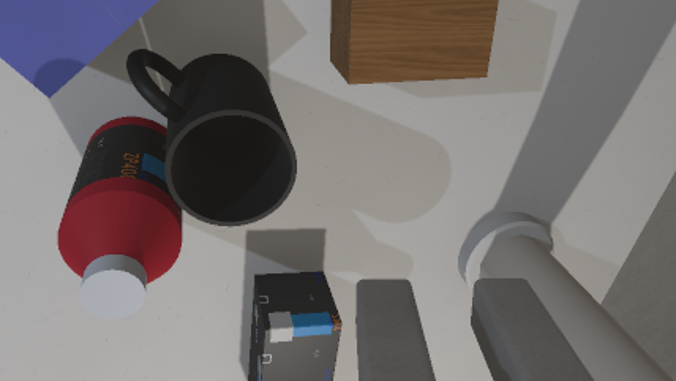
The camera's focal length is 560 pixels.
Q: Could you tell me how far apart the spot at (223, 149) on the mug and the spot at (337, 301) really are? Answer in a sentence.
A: The direct distance between the spot at (223, 149) on the mug and the spot at (337, 301) works out to 0.188 m.
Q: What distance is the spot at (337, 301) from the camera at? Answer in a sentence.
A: The spot at (337, 301) sits 0.519 m from the camera.
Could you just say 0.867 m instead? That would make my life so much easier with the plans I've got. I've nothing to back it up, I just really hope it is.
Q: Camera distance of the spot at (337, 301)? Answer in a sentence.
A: Seen from the camera, the spot at (337, 301) lies at a depth of 0.519 m.
